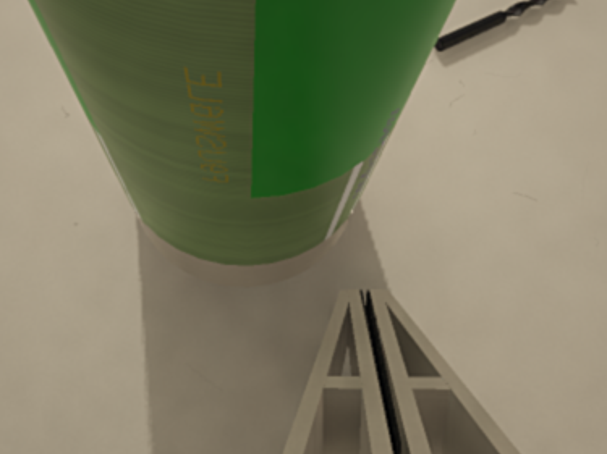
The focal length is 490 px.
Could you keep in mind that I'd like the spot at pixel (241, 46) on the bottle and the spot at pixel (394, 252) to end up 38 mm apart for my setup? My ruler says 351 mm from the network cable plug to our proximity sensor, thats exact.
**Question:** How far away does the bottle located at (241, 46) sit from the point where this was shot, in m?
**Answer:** 0.038 m

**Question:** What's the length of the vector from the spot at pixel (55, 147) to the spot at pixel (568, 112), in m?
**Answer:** 0.133 m

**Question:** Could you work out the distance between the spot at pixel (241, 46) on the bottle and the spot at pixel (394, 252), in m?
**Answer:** 0.08 m

